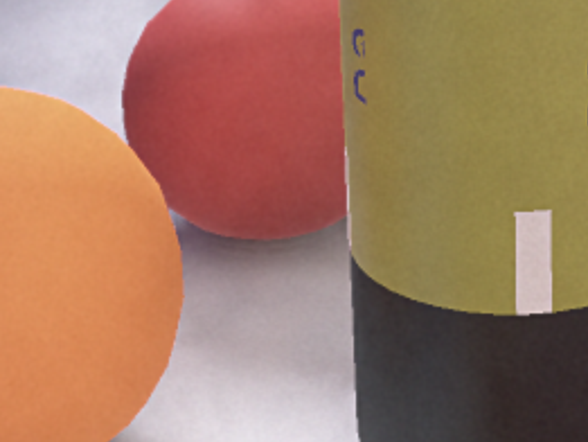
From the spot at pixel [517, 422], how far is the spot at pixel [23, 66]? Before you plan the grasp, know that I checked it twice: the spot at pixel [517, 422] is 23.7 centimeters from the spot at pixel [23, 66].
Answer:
The stated value is 23.7 centimeters.
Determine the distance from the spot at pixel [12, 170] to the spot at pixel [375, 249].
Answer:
I get 6.6 centimeters.
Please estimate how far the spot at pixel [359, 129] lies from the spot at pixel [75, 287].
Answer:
Straight line: 5.7 centimeters.
